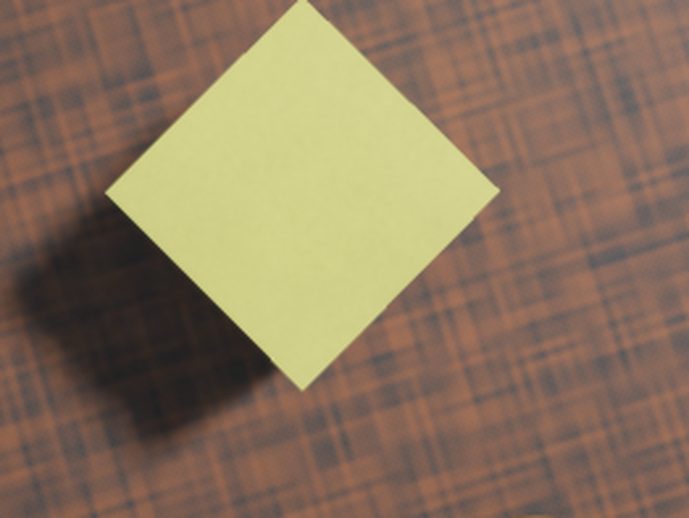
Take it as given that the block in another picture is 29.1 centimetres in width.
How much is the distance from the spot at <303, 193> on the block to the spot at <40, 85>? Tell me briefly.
~7.5 centimetres
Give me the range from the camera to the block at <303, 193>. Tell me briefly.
Somewhere near 15.7 centimetres.
